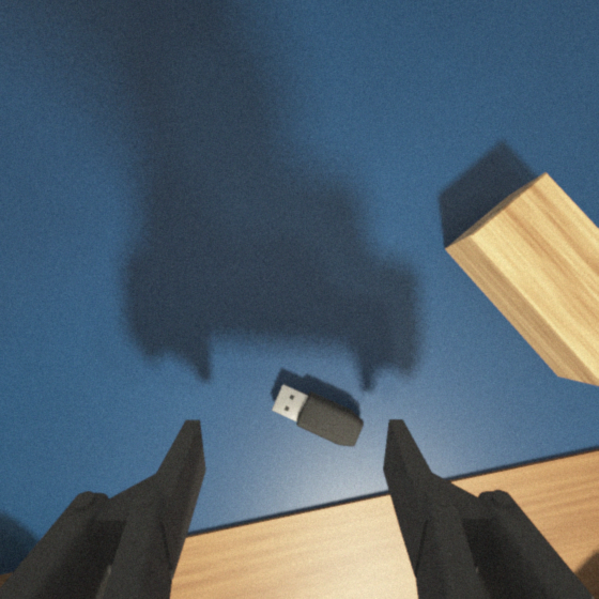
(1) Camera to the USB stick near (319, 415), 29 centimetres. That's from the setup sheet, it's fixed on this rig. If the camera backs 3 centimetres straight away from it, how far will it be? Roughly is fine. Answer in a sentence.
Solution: That comes to 32 centimetres.
